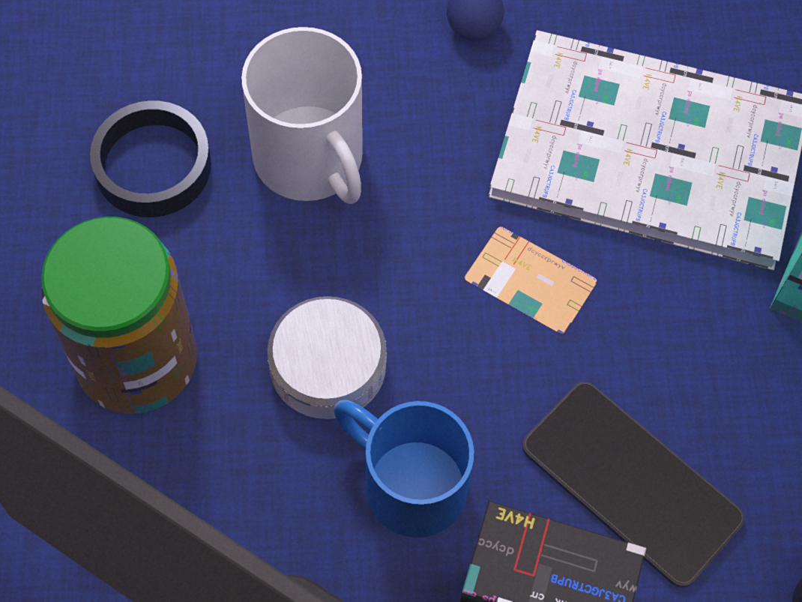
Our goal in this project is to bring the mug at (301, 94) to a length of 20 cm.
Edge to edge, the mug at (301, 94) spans 8.4 cm.
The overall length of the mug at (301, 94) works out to 13.4 cm.
